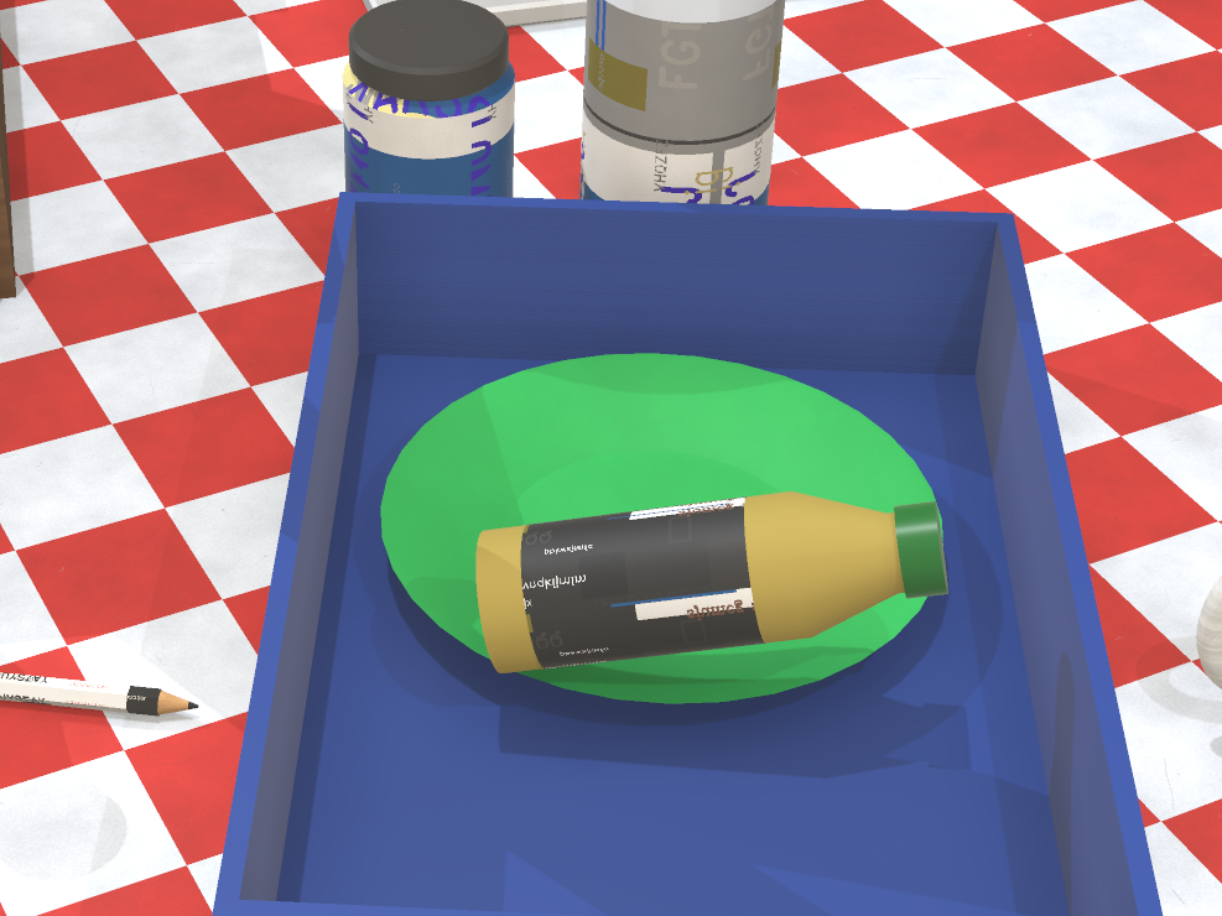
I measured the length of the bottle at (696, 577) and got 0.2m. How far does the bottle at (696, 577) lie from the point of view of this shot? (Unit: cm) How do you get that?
Real size: about 20.0 cm (as stated)
Opposite edges: (478, 603), (942, 547)
Size in the image = sqrt((942 - 478)^2 + (603 - 547)^2) = 467 px
Focal length: about 2640 px
Distance from the camera = focal length * real size / size in the image = 2640 * 20.0 / 467 = 113.1 cm
